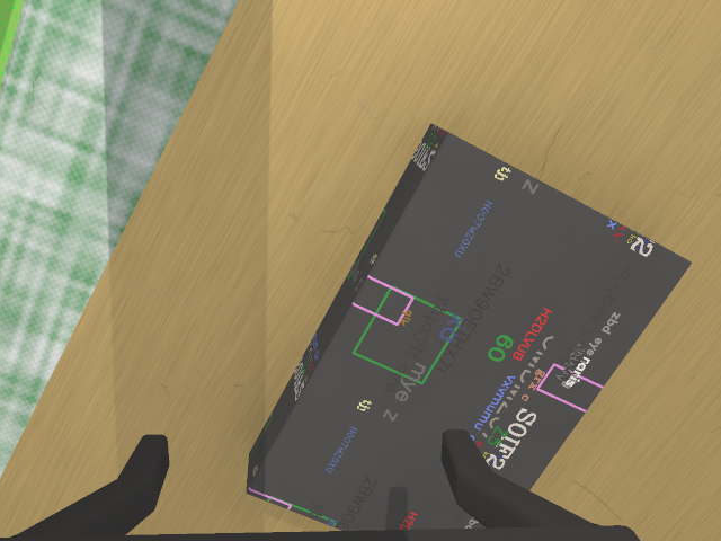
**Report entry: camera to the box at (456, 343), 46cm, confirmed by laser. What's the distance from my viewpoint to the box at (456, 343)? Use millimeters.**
460 millimetres.

